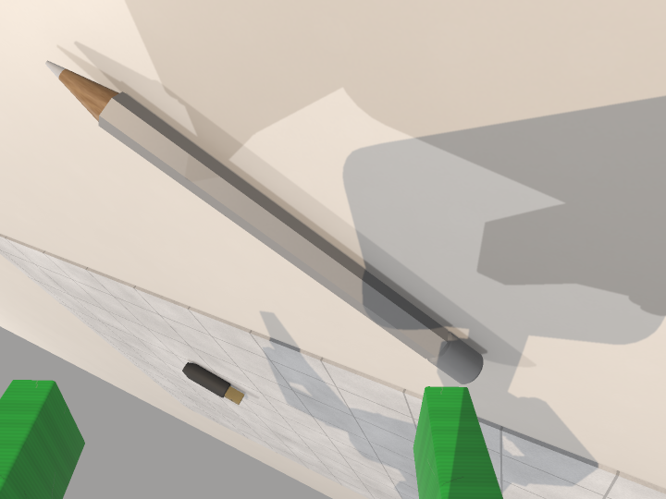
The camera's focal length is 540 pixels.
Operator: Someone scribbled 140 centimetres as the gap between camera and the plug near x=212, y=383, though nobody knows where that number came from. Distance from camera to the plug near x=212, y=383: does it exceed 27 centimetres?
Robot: Yes
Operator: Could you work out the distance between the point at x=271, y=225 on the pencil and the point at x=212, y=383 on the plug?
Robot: 26 centimetres
